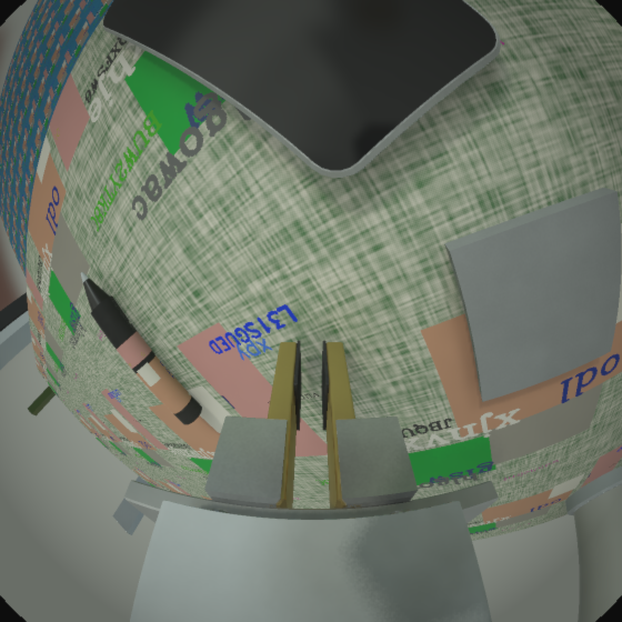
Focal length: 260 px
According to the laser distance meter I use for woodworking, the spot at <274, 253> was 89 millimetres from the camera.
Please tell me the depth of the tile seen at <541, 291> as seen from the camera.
61 millimetres
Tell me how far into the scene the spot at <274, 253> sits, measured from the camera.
89 millimetres
